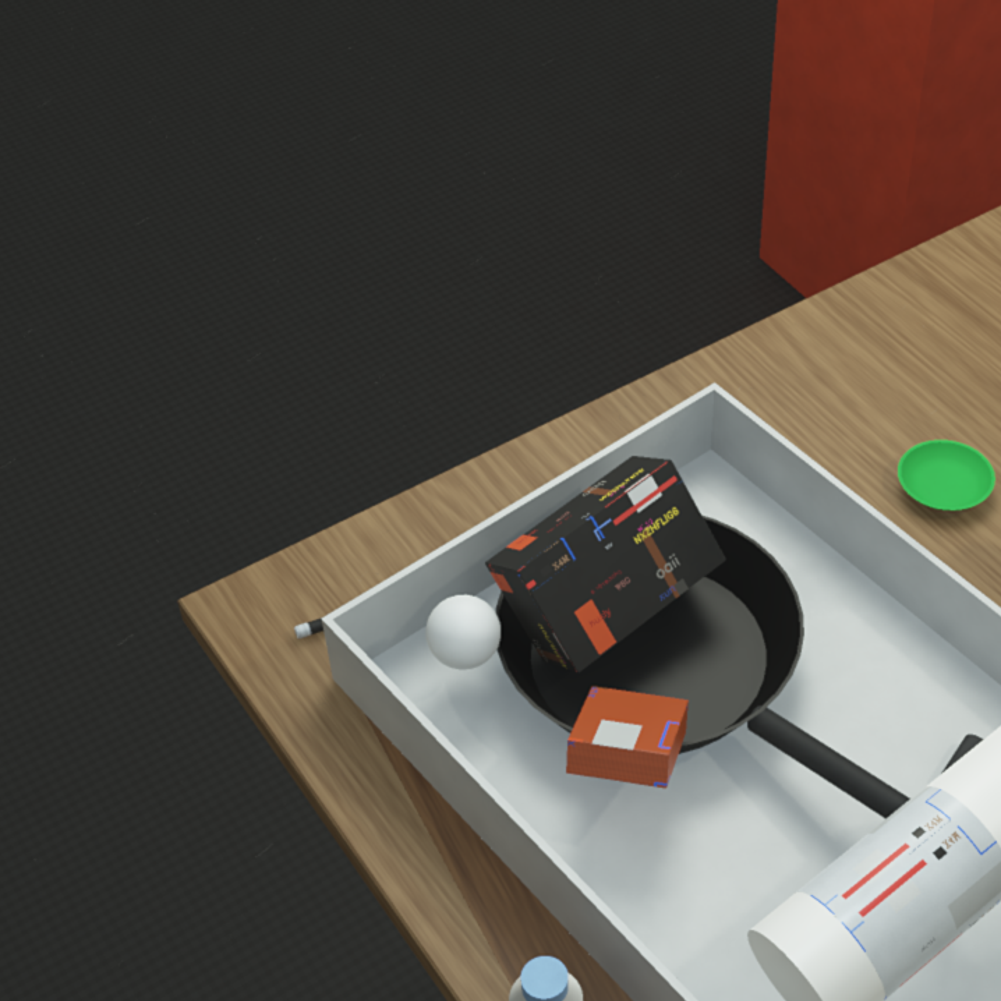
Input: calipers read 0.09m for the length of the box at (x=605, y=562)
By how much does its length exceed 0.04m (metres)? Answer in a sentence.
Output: Going by the figure you gave, it's 0.05m.
